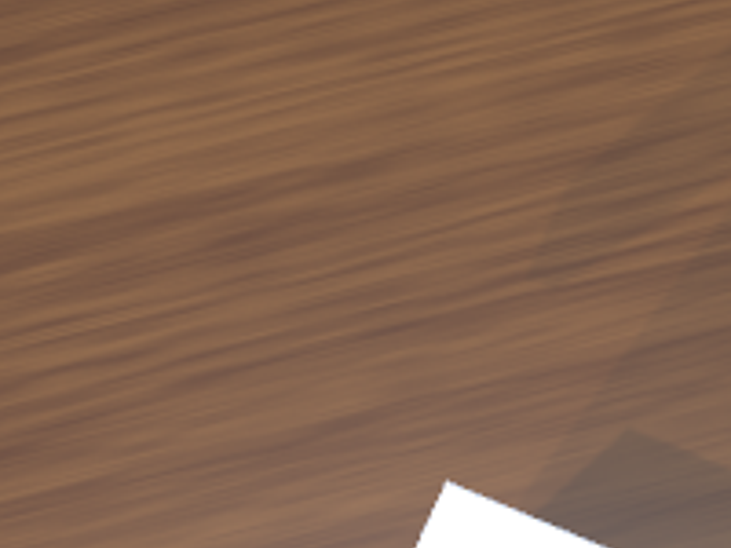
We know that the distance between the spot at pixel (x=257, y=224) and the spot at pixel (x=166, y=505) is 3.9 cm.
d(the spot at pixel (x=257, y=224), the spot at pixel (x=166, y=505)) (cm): 3.9
